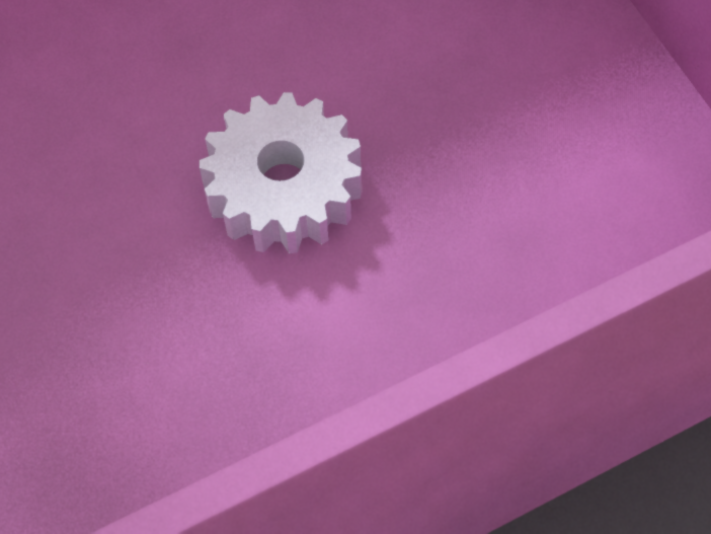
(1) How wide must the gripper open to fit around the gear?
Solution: 4.6 cm
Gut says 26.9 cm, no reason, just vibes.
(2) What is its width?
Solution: 4.6 cm
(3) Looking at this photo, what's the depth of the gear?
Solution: 39.6 cm
